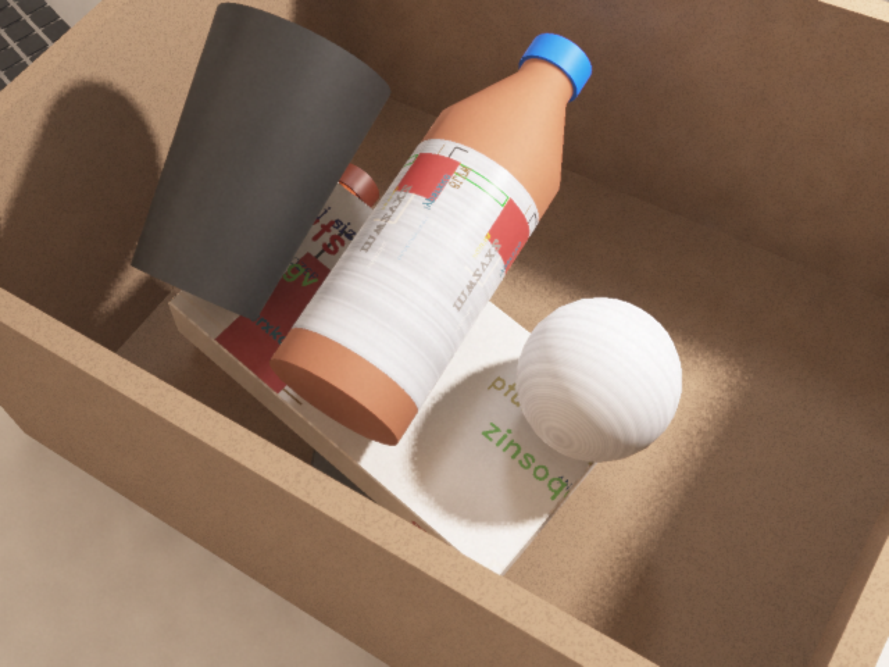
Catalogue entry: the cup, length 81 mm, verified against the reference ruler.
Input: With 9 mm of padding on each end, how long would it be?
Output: That comes to 99 mm.
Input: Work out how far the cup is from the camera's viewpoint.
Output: The depth is 311 mm.
